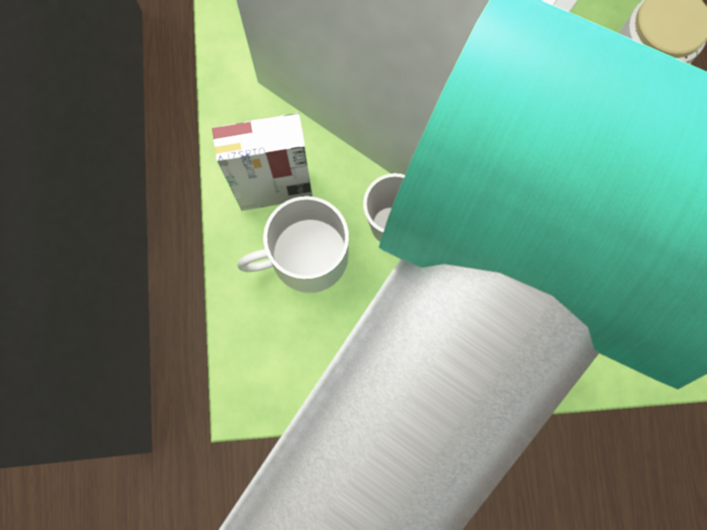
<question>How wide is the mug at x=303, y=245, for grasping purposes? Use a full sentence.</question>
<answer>Measured across, the mug at x=303, y=245 comes to 9.7 centimetres.</answer>
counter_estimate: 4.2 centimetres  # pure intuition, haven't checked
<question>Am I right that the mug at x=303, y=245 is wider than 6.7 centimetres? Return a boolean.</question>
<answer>True</answer>
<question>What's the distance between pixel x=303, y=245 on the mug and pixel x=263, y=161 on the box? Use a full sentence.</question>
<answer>In the real scene, pixel x=303, y=245 on the mug and pixel x=263, y=161 on the box are separated by 16 centimetres, point to point.</answer>
